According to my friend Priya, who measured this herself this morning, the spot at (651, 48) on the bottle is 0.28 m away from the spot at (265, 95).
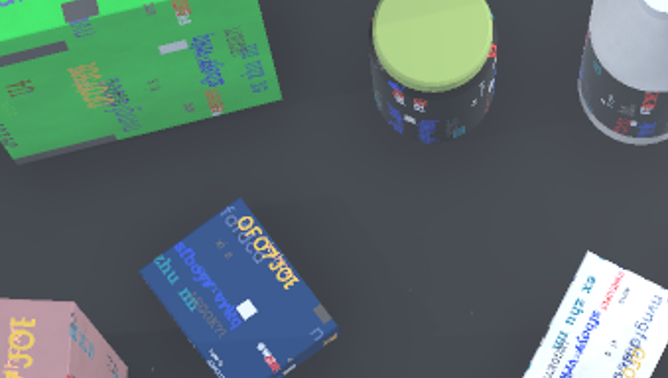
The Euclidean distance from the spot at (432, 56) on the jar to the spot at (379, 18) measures 0.04 m.
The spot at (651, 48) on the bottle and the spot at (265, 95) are 0.28 m apart.
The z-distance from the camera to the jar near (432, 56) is 1.49 m.
